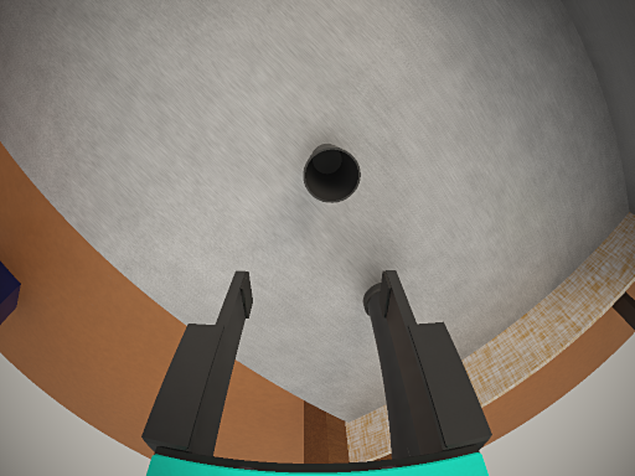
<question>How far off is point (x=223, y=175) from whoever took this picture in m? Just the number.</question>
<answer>0.5</answer>
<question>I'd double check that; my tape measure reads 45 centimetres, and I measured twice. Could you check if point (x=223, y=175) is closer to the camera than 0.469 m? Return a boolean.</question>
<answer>True</answer>
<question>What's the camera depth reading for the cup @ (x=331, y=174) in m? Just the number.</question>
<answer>0.448</answer>
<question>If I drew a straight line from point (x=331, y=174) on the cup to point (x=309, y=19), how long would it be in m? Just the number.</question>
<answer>0.235</answer>
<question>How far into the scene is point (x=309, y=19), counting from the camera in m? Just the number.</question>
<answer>0.35</answer>
